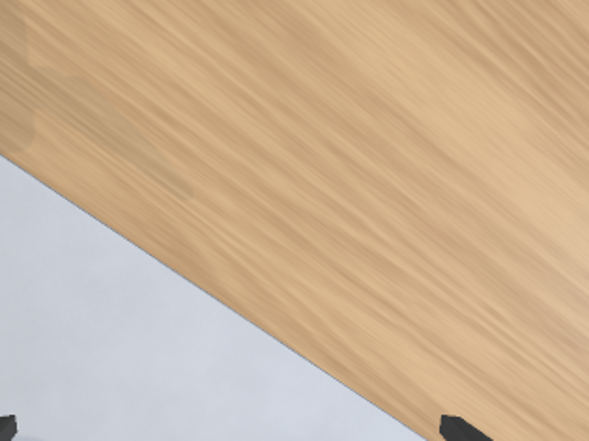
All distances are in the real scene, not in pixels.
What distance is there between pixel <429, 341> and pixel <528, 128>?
I get 99 mm.
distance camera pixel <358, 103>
Somewhere near 198 mm.
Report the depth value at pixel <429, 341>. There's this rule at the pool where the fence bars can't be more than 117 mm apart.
Depth: 218 mm.
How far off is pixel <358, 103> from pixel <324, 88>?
I'd say 15 mm.
